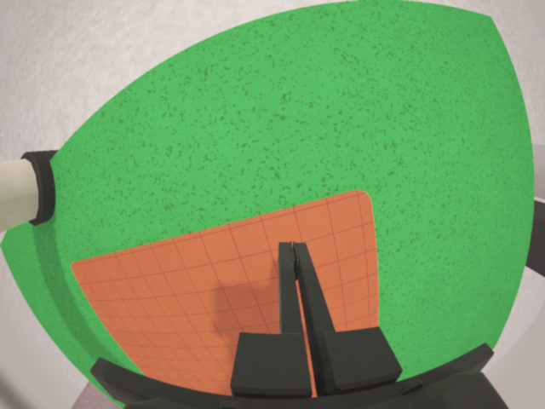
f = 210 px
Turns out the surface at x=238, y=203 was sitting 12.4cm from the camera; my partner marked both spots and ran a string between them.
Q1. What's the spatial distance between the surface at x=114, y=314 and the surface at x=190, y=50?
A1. Straight line: 23.1cm.

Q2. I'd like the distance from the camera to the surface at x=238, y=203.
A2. 12.4cm from the camera.

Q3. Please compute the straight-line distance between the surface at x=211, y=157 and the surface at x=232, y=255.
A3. Straight line: 6.1cm.

